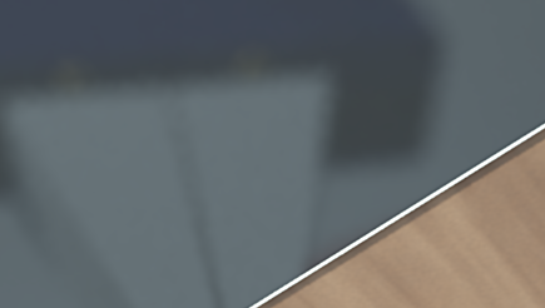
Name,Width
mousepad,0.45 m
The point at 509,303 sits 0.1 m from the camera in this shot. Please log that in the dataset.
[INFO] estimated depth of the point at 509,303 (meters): 0.1
